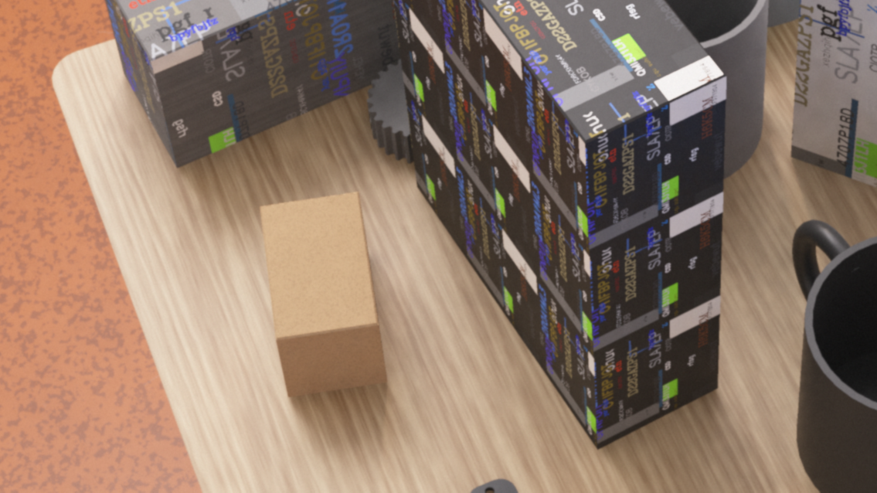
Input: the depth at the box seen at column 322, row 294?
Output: 1.119 meters.
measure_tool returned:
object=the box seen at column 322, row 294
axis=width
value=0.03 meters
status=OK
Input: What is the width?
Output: 0.03 meters.
